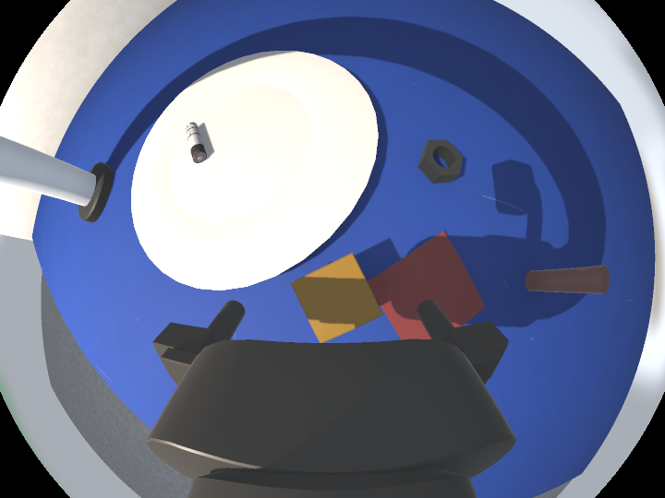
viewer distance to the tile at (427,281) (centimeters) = 15.6
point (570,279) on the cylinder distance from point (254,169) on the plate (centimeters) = 26.6
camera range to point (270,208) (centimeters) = 16.7
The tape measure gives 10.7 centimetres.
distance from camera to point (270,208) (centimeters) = 10.7
